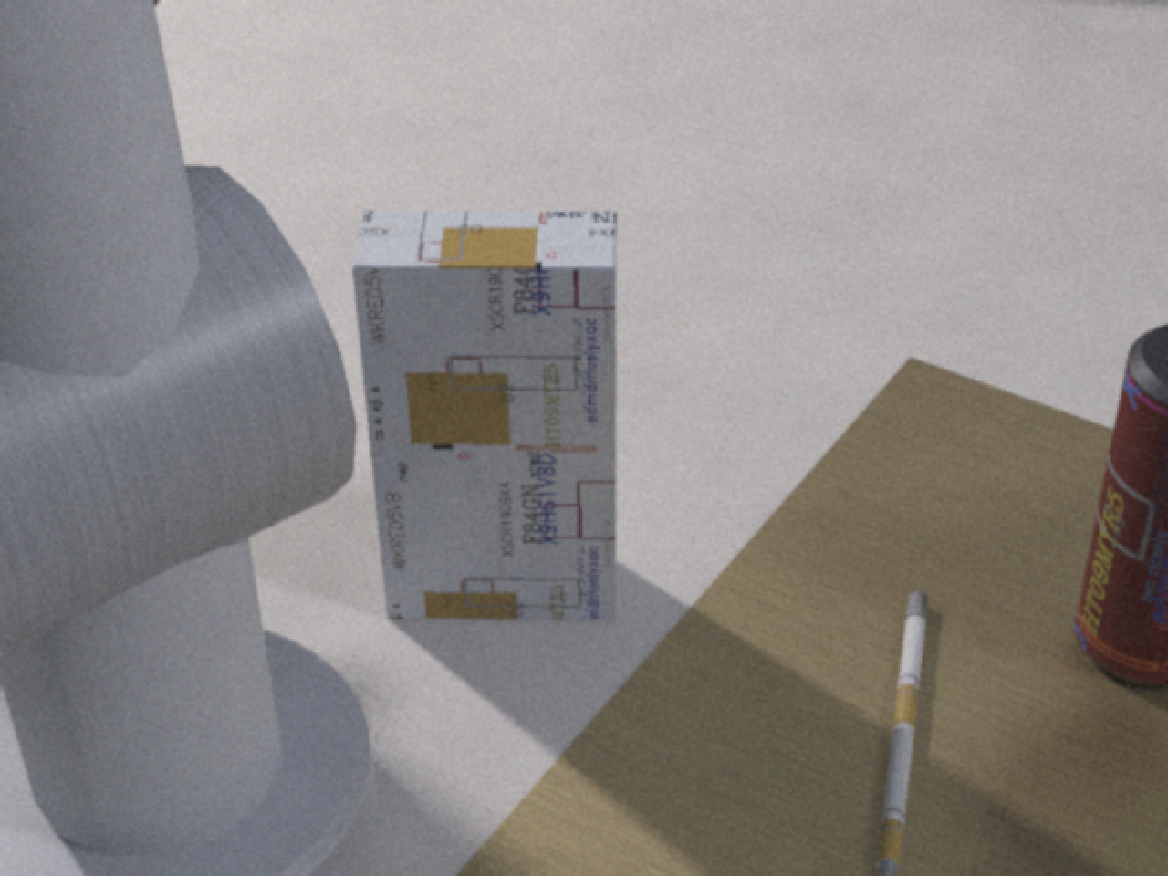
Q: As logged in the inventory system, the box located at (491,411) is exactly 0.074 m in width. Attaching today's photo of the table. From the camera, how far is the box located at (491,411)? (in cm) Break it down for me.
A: Actual size ≈ 7.4 cm, as given
Endpoints: (367, 416), (615, 416)
Size in the image = 615 - 367 = 248 px
Focal length ≈ 2020 px
Depth = focal length * actual size / size in the image = 2020 * 7.4 / 248 = 60.3 cm
